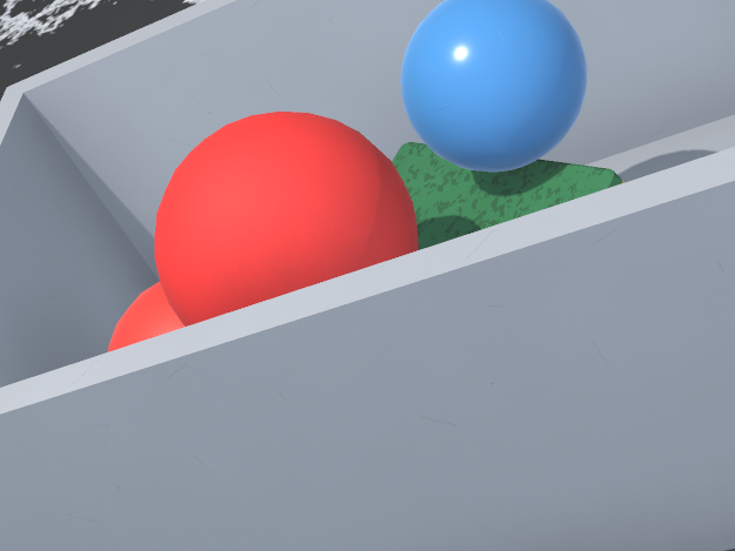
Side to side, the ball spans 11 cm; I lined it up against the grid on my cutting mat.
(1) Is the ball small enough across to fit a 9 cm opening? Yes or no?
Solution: No.
